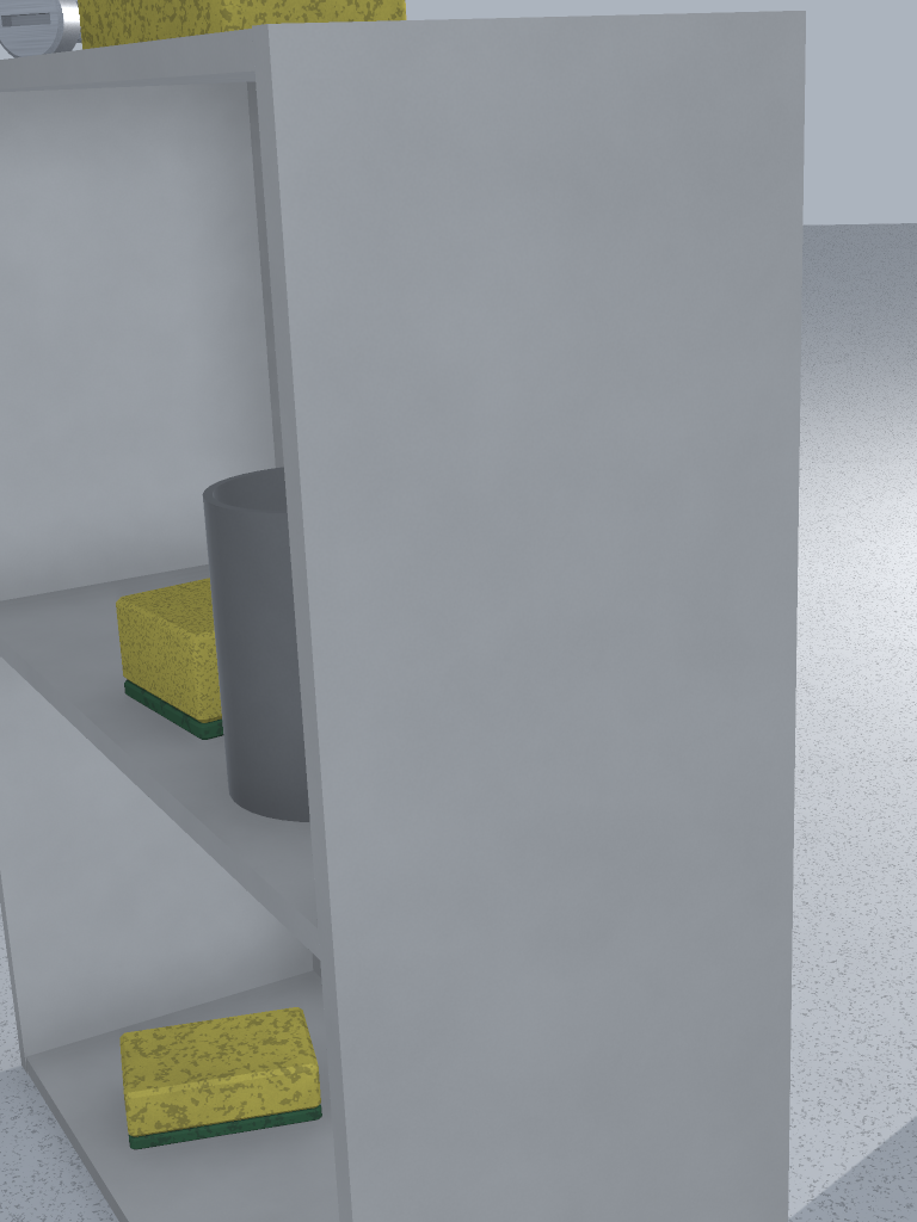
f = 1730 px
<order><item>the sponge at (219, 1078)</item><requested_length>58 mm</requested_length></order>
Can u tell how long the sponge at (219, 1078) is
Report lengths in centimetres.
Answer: 8.6 centimeters.
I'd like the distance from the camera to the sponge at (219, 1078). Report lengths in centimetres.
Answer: 77.8 centimeters.
